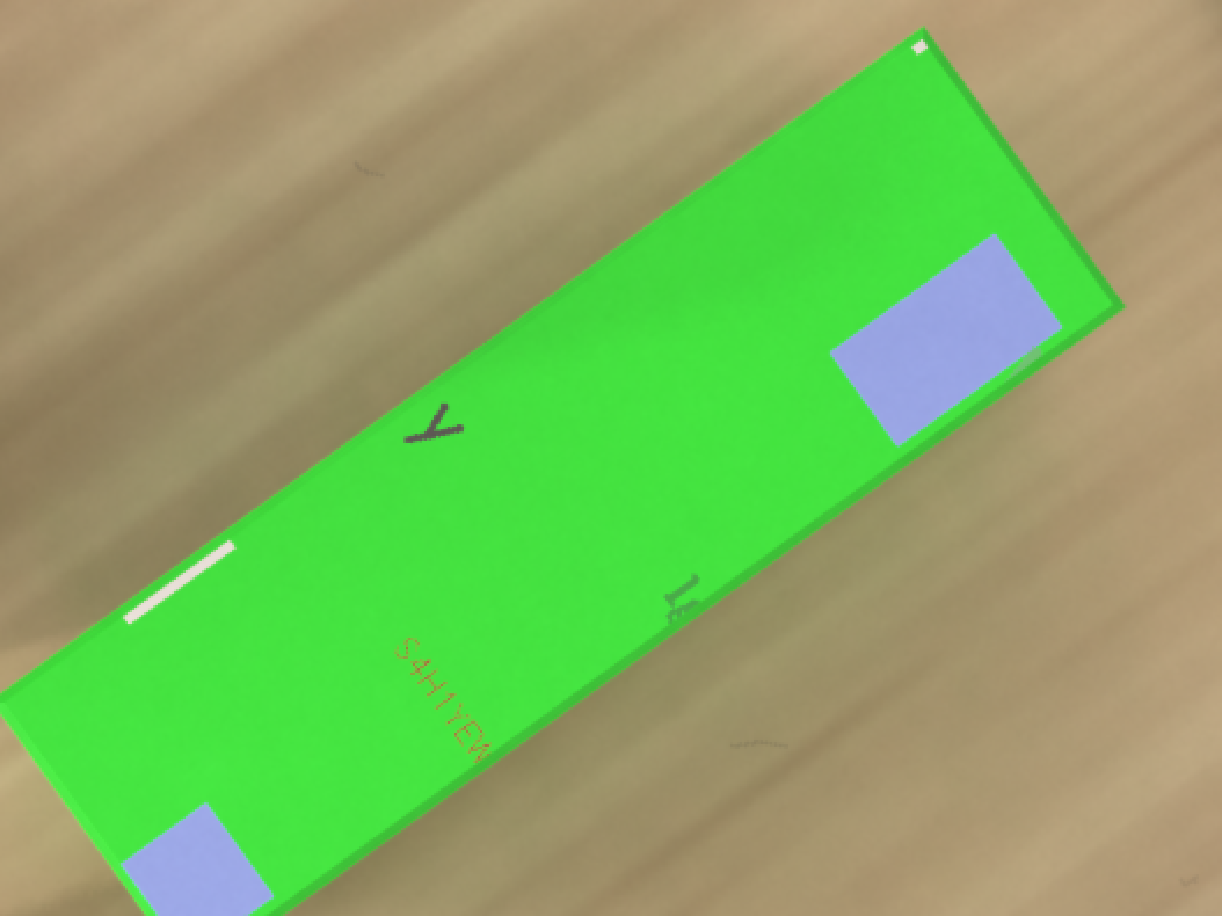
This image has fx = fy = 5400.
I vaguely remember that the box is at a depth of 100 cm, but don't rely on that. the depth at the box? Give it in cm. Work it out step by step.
Actual span: about 8.5 cm
Endpoints: (93, 839), (1024, 167)
Span in the image = sqrt((1024 - 93)^2 + (839 - 167)^2) = 1148 px
Distance from the camera = focal length * actual span / span in the image = 5400 * 8.5 / 1148 = 40.0 cm
